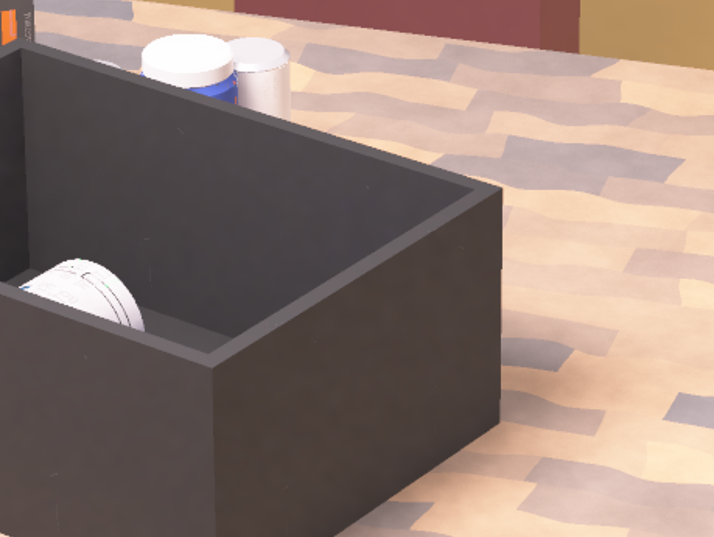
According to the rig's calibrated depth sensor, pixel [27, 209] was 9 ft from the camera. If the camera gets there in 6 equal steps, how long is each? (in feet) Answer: 1.5 ft
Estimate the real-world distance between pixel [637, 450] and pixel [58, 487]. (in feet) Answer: 1.1 ft
